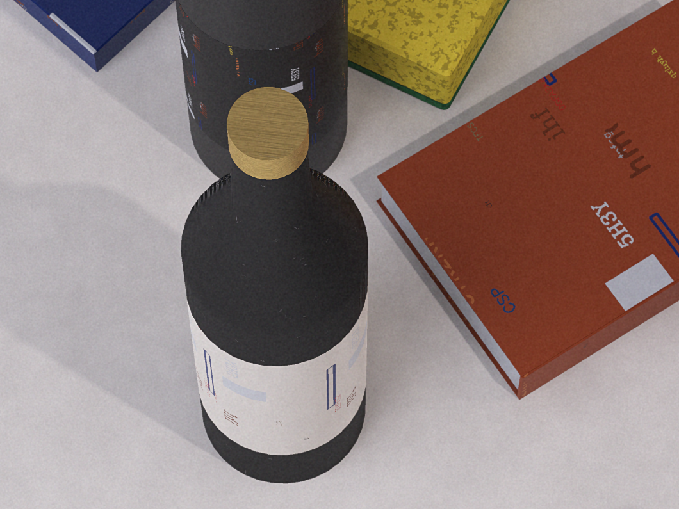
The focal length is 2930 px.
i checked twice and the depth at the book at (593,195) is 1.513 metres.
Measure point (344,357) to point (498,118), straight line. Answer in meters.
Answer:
0.223
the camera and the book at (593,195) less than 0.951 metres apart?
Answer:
No
